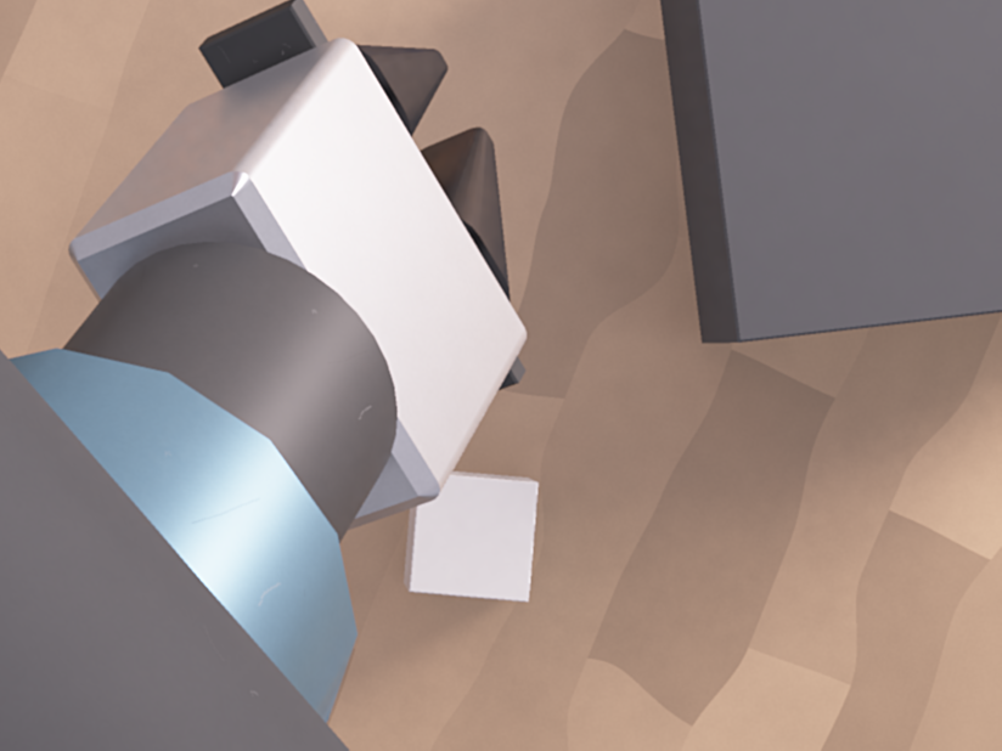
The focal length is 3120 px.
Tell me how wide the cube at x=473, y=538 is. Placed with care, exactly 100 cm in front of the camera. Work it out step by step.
Distance from the camera = 100.0 cm (as stated)
Edge pixels: (409, 529), (532, 540)
Apparent span = √((532 − 409)² + (540 − 529)²) = 123 px
True span = distance from the camera × apparent span ÷ focal length = 100.0 × 123 ÷ 3120 = 3.9 cm
